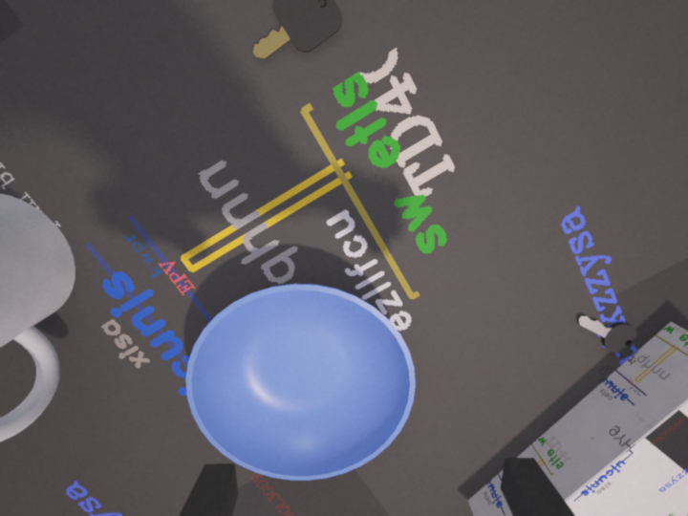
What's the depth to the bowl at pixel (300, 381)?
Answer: 24.8cm
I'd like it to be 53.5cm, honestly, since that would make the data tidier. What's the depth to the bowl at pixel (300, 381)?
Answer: 24.8cm
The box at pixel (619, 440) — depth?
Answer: 23cm
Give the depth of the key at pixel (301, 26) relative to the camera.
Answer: 19cm
